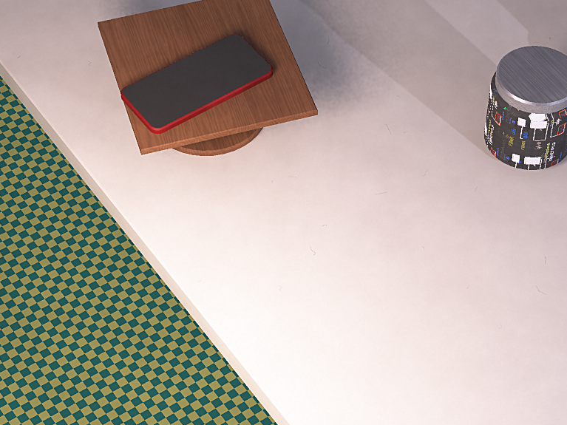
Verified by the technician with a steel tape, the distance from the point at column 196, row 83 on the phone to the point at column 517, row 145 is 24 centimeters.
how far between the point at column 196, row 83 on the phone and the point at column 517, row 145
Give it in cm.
24 centimeters
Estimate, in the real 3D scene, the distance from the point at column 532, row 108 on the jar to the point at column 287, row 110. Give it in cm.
18 centimeters
